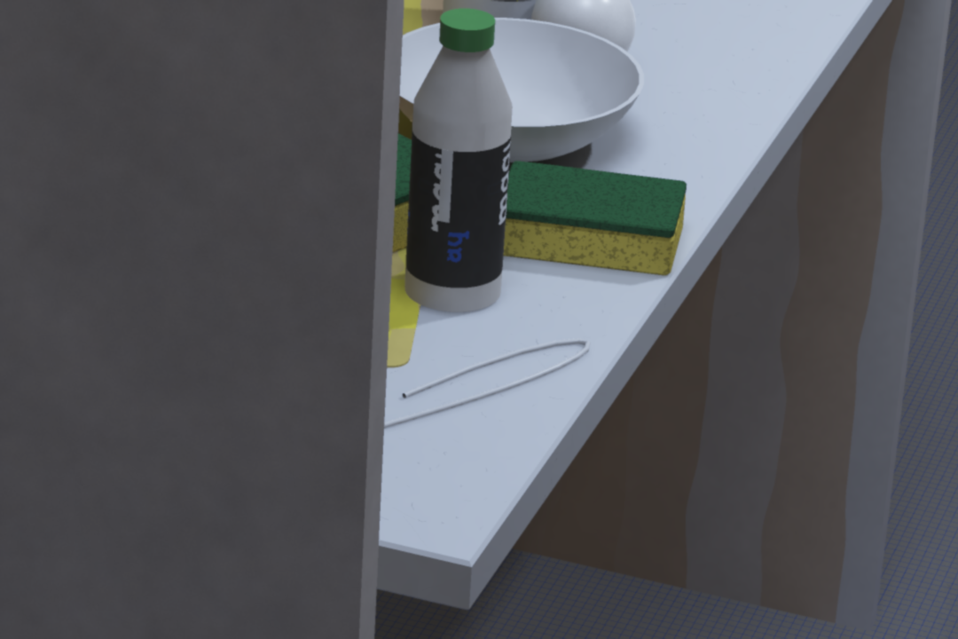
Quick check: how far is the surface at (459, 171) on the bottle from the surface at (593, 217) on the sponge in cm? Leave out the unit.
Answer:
12
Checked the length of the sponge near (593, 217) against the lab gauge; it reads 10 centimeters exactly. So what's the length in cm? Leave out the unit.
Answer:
10
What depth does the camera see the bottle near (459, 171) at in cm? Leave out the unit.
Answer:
199
